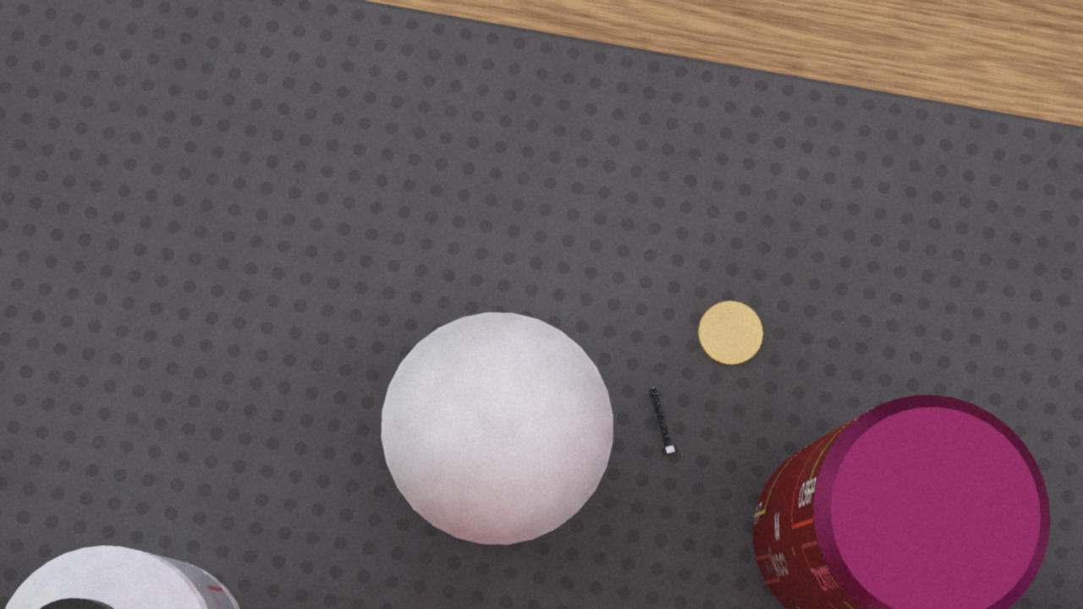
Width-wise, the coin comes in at 2.2 cm.
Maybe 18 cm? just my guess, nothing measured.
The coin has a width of 2.2 cm.
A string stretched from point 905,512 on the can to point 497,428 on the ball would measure 12.5 cm.
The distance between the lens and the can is 50.4 cm.
